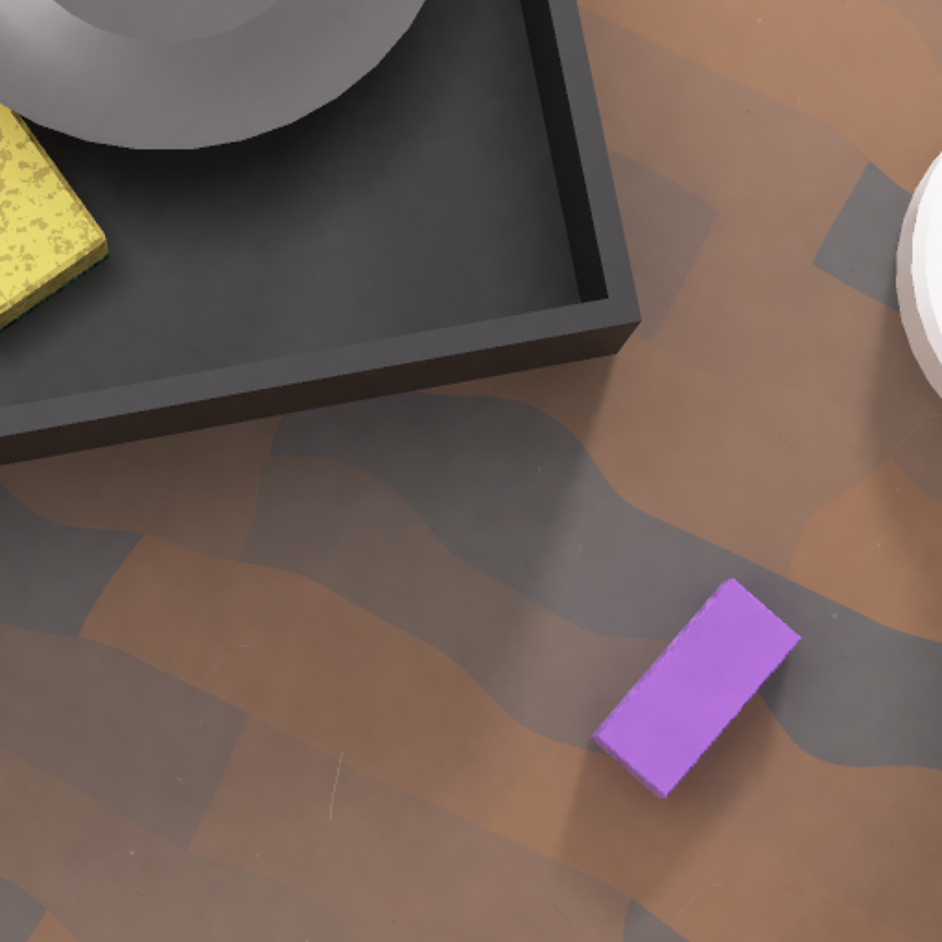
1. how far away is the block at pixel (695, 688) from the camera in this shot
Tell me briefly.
The camera is separated from the block at pixel (695, 688) by 41in.
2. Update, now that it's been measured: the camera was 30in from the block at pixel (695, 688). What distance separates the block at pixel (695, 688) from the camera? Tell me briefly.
The camera sees the block at pixel (695, 688) at a depth of 30in.
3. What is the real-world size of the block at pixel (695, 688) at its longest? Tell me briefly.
The span of the block at pixel (695, 688) along its longest direction is 2.1in.
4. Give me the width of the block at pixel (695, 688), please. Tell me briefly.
In reality, the block at pixel (695, 688) is 1in wide.
